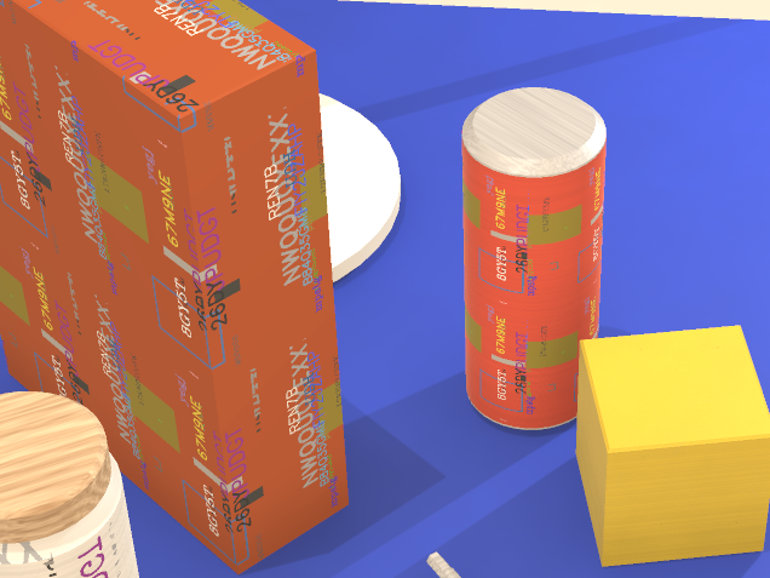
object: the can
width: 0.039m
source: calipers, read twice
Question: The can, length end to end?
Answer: approx. 0.104m

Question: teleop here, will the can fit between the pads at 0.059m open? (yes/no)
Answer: yes

